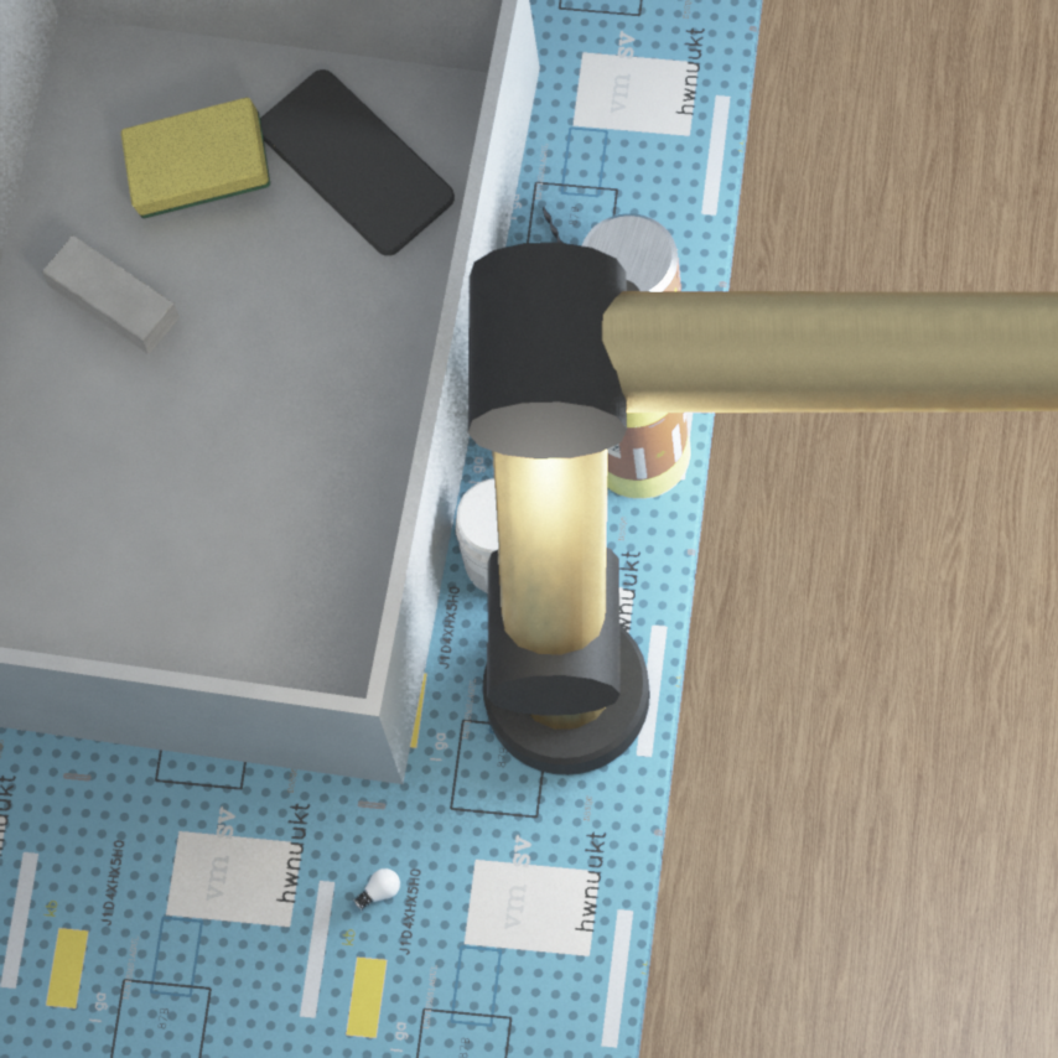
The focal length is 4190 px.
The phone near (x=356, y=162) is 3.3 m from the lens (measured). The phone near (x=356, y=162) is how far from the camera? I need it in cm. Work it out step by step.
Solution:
Distance from the camera = 330.0 cm (from the question)
No estimate is needed, so the answer is 330.0 cm.
